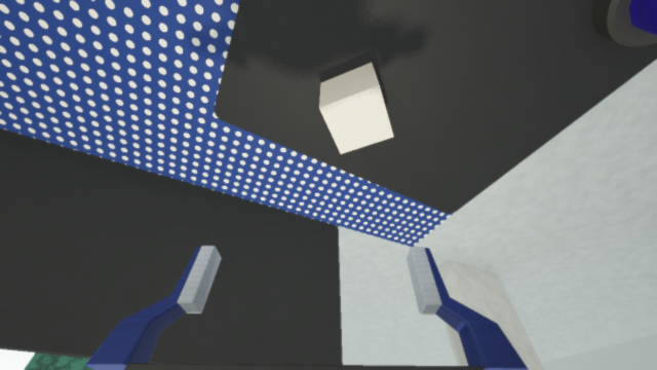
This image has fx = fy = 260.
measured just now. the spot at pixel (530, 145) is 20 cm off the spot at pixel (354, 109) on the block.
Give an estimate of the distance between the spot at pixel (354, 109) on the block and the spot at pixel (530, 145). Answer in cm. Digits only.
20

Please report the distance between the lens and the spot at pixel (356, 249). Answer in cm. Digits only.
146.3

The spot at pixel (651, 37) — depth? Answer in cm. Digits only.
18.2

